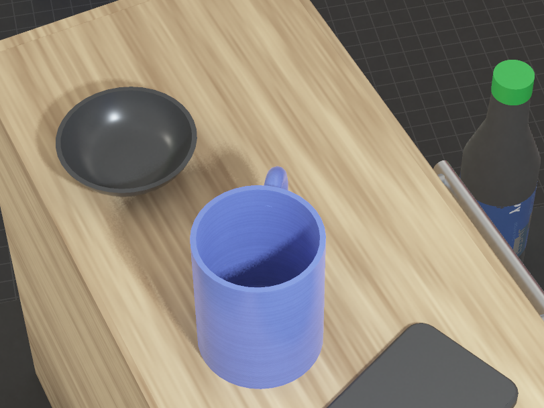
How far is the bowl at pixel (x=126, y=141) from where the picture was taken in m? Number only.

0.991

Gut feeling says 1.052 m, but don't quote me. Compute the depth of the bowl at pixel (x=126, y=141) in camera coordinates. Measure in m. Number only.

0.991

